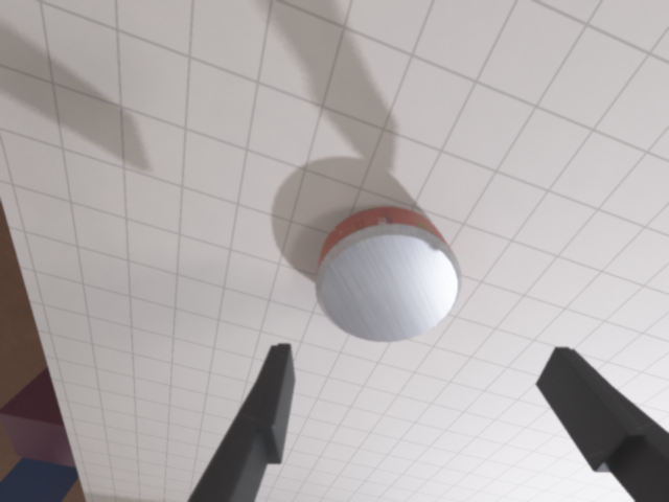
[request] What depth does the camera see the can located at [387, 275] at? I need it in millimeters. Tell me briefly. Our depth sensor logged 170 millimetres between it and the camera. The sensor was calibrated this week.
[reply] That's 170 millimetres.
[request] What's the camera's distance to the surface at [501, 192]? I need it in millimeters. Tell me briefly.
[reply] 181 millimetres from the camera.
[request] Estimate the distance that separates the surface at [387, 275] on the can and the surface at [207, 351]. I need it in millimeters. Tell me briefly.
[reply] Straight line: 200 millimetres.
